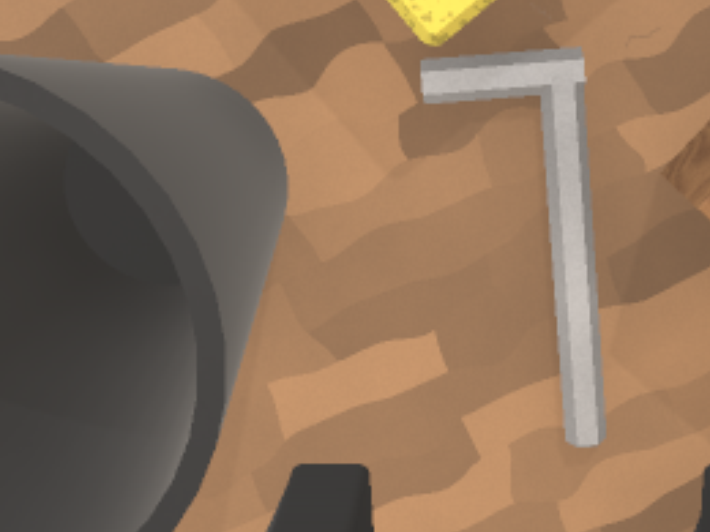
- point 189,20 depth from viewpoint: 22.8cm
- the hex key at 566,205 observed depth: 22.2cm
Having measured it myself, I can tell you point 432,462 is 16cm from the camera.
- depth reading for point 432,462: 16cm
